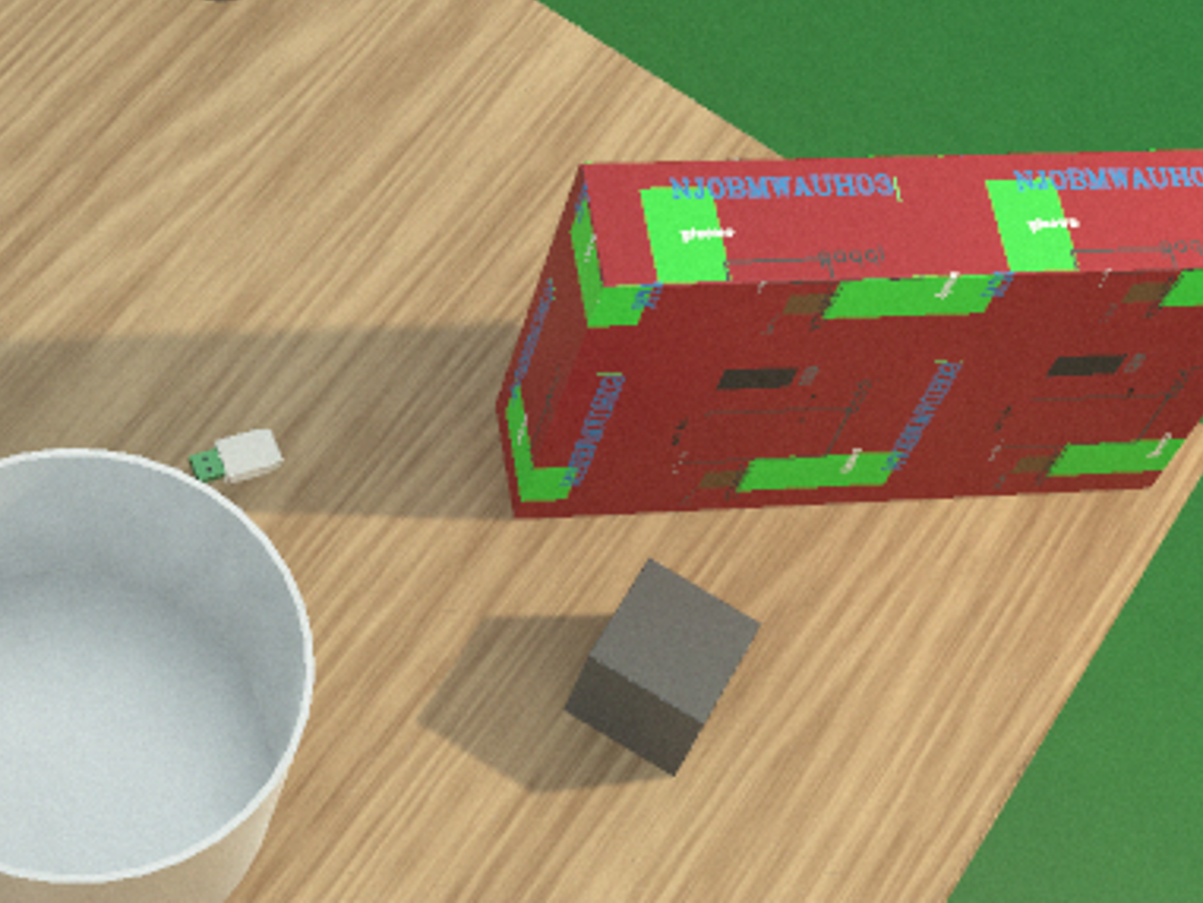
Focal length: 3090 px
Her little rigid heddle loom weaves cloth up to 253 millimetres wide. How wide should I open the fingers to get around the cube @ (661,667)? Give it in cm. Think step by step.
Distance from the camera ≈ 119.7 cm
Edges: (604, 633), (716, 699)
Size in pixels = sqrt((716 - 604)^2 + (699 - 633)^2) = 130 px
Physical size = distance from the camera * size in pixels / focal length = 119.7 * 130 / 3090 = 5.0 cm
